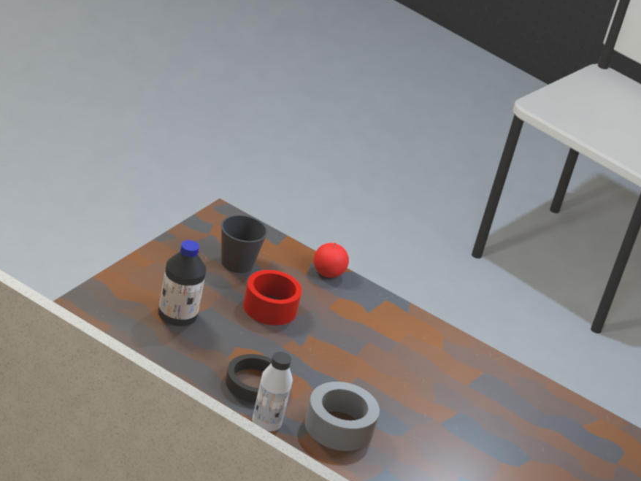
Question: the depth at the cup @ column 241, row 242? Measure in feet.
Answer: 9.3 ft

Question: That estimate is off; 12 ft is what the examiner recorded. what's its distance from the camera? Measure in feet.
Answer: 12 ft

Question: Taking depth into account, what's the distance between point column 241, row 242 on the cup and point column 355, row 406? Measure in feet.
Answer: 1.7 ft

